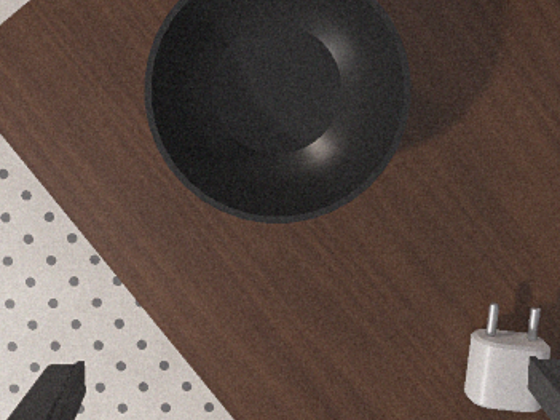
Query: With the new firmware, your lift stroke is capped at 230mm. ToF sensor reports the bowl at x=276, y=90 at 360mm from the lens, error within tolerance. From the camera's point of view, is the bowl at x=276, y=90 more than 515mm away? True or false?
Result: False.
